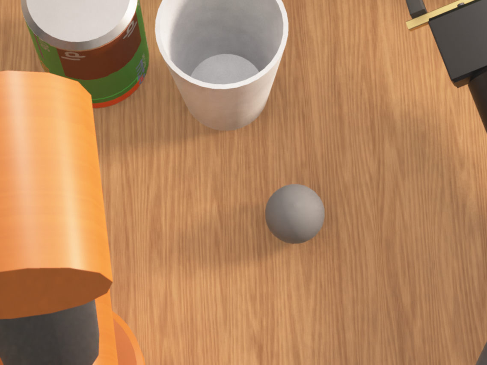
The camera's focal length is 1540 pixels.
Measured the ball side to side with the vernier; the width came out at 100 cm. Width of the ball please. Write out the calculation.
100 cm can't be right, so I'll go by the picture.
Depth: about 101.0 cm
Opposite edges: (265, 213), (324, 213)
Span in the image = 324 - 265 = 59 px
Real span = depth * span in the image / focal length = 101.0 * 59 / 1540 = 3.9 cm
